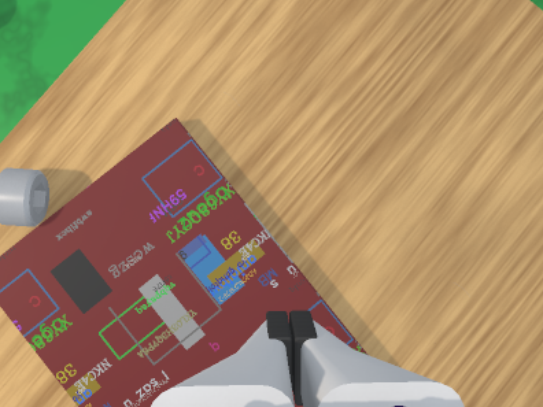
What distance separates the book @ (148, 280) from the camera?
Close to 27.8 cm.
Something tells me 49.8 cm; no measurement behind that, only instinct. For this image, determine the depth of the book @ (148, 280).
Maybe 27.8 cm.
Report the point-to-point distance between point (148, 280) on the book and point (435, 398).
approx 20 cm
